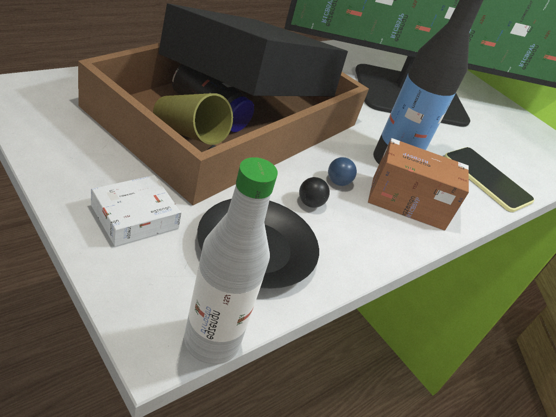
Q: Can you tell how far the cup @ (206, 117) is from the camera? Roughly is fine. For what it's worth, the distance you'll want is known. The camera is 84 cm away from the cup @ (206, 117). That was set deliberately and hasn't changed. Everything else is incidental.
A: From what you told me, 84 cm.
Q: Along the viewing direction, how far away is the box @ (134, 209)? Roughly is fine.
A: The depth is 68 cm.
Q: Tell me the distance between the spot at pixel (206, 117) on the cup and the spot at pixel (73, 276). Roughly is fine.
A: I get 33 cm.
